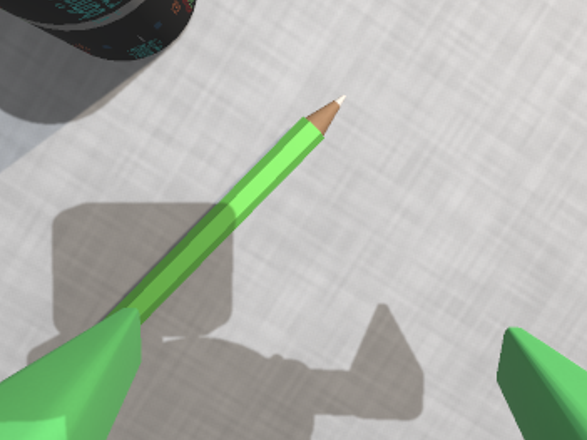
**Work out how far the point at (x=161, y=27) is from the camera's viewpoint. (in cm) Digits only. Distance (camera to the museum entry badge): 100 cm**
17.6

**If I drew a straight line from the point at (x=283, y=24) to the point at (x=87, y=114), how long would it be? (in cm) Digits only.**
7.6

